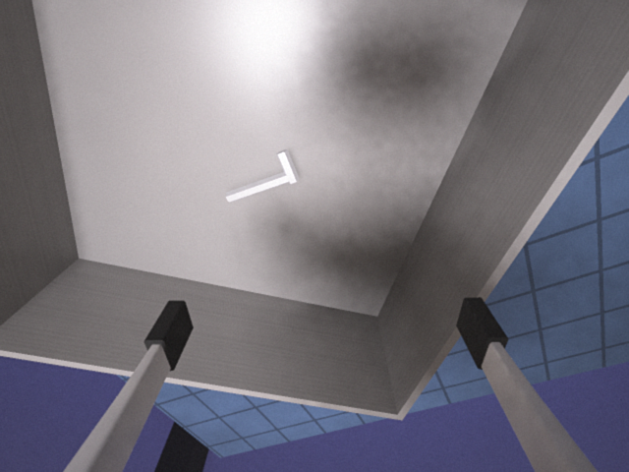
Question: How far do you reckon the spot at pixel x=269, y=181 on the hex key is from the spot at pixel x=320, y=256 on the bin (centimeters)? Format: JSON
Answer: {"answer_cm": 6.6}

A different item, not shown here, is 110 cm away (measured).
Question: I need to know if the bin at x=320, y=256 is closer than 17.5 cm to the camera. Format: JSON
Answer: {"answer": false}

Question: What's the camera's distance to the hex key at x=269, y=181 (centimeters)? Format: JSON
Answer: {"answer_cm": 18.8}

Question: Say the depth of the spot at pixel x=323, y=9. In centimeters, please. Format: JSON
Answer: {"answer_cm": 14.9}

